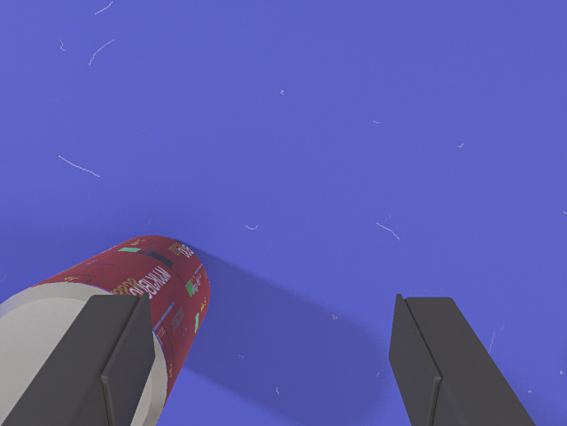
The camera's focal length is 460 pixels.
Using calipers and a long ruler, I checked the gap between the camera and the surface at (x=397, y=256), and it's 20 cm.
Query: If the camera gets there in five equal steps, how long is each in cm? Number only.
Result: 4
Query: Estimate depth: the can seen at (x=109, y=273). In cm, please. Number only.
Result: 12.3
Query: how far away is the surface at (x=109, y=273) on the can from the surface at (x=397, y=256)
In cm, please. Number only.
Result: 12.3
